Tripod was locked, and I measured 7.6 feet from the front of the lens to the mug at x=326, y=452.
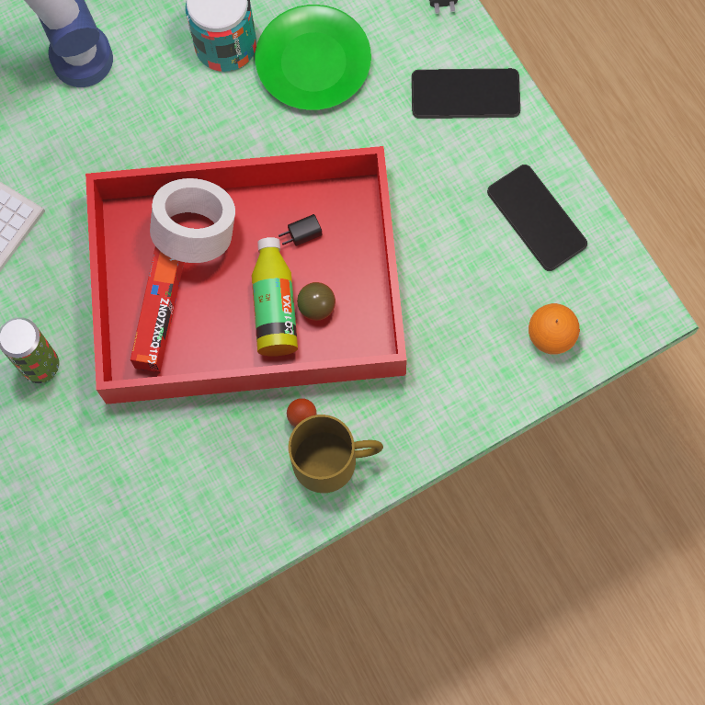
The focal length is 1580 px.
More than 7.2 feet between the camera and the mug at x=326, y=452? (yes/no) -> yes
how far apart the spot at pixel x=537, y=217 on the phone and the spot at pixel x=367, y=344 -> Going straight from the spot at pixel x=537, y=217 on the phone to the spot at pixel x=367, y=344 covers 1.1 feet.
